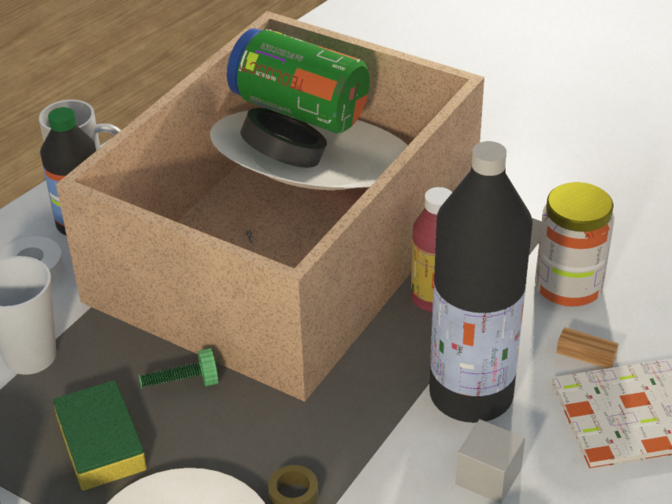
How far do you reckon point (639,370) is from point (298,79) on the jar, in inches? Roughly 19.3 in.
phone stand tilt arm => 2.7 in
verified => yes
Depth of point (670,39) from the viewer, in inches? Roughly 72.3 in.
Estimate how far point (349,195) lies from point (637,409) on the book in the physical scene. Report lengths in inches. Roughly 18.2 in.
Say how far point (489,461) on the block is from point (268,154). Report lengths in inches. Roughly 17.5 in.
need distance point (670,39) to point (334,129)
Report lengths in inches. Roughly 25.1 in.
